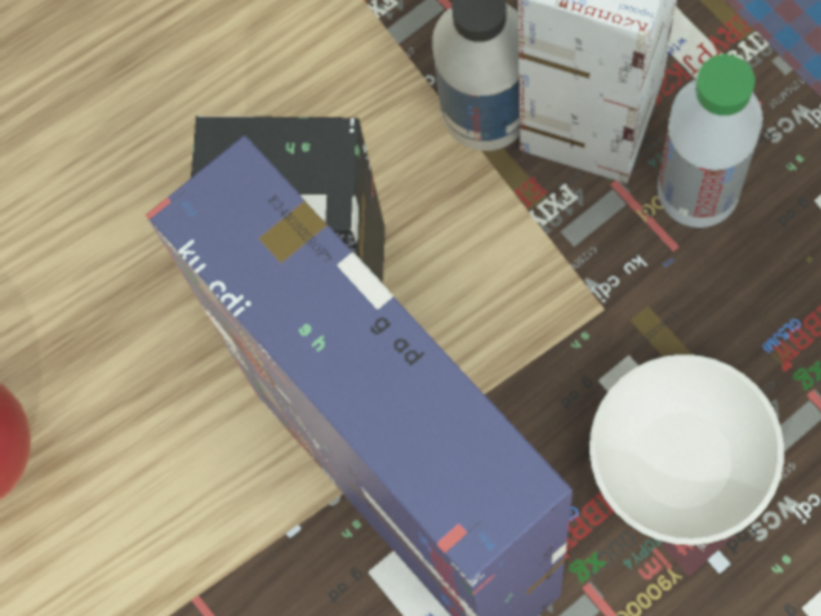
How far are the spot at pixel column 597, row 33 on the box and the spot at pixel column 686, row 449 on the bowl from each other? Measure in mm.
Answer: Approx. 262 mm
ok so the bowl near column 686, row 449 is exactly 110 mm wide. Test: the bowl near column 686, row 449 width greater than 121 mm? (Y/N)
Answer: N
